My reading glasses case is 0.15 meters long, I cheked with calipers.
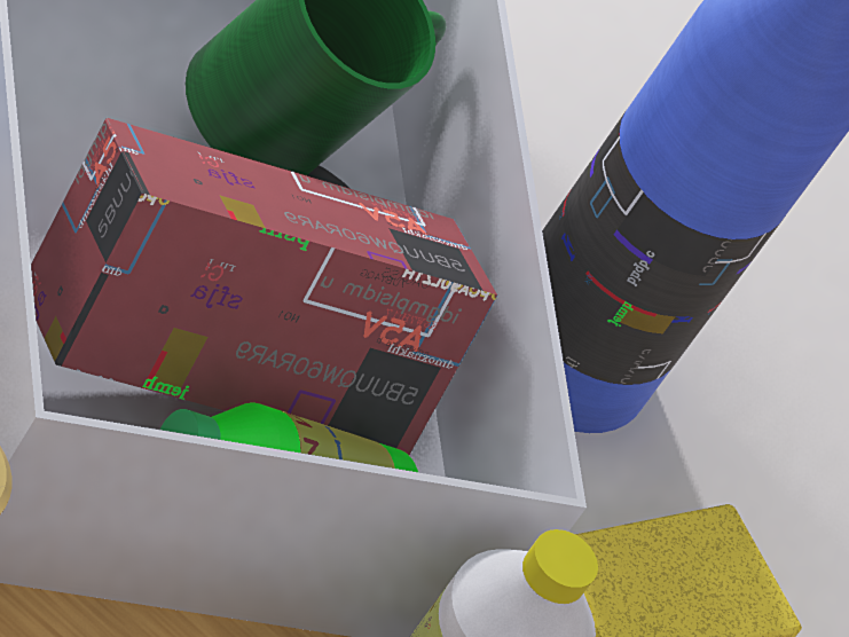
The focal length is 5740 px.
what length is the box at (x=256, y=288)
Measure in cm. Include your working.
Depth ~ 259.6 cm
Endpoints: (49, 231), (465, 353)
Size in pixels = sqrt((465 - 49)**2 + (353 - 231)**2) = 434 px
True size = depth * size in pixels / focal length = 259.6 * 434 / 5740 = 19.6 cm
